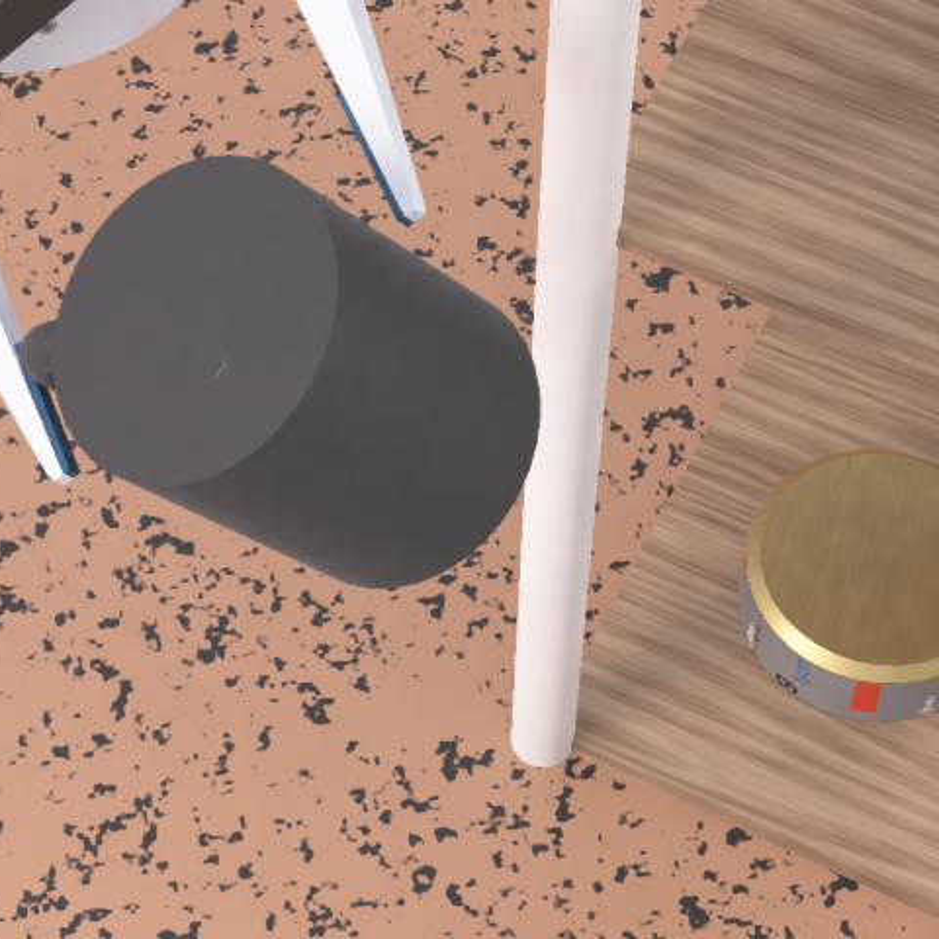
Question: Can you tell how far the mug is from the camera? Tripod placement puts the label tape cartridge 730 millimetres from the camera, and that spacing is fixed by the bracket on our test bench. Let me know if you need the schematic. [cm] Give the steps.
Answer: Actual size ≈ 6.6 cm
Edge pixels: (207, 517), (386, 237)
Size in pixels = sqrt((386 - 207)^2 + (517 - 237)^2) = 332 px
Focal length ≈ 3160 px
Distance = focal length * actual size / size in pixels = 3160 * 6.6 / 332 = 62.8 cm
